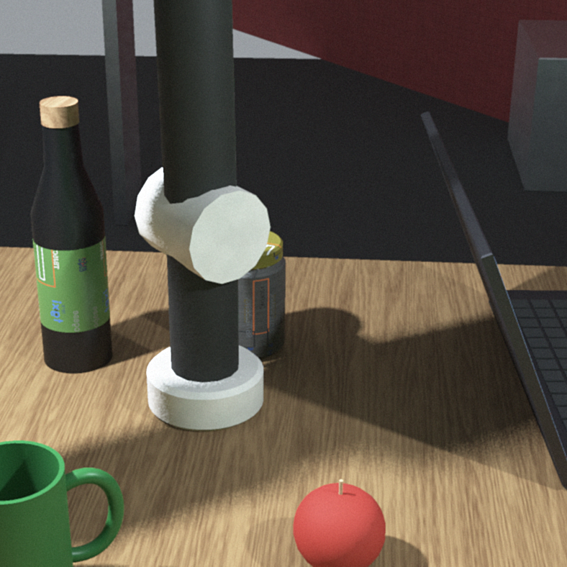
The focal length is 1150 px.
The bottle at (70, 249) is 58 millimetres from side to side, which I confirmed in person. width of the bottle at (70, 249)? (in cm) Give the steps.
Actual span = 5.8 cm (given)
There's nothing to calculate: the width is 5.8 cm.
